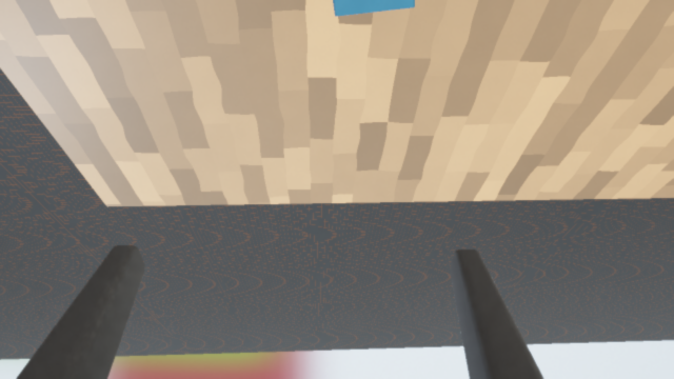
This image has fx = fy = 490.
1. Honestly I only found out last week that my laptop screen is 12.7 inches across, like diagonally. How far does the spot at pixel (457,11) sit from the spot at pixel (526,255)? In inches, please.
104.8
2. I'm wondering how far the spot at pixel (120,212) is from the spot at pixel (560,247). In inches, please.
88.1
